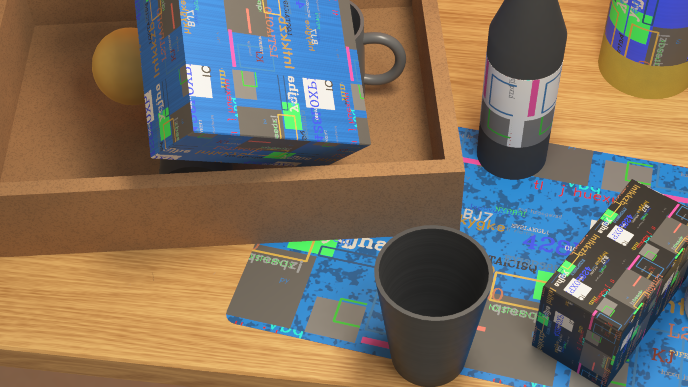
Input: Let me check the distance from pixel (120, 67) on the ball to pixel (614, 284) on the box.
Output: Between pixel (120, 67) on the ball and pixel (614, 284) on the box, the distance is 0.437 m.
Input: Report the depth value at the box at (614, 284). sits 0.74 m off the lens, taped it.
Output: The distance from the camera to the box at (614, 284) is 0.74 m.
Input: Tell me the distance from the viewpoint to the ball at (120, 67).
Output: In camera coordinates, the ball at (120, 67) has a depth of 0.891 m.
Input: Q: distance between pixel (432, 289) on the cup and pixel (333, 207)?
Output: The direct distance between pixel (432, 289) on the cup and pixel (333, 207) works out to 0.11 m.
